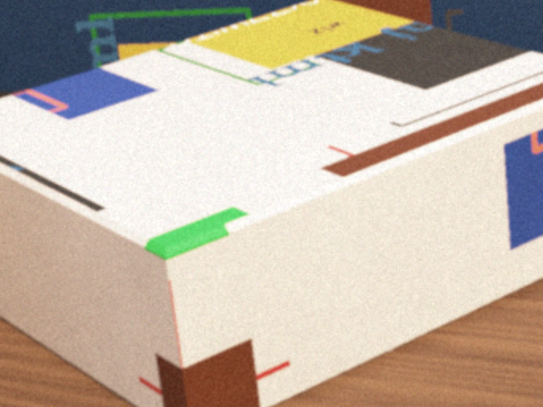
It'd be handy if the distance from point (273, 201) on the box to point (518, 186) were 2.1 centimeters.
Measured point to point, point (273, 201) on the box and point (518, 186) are 4.2 centimeters apart.
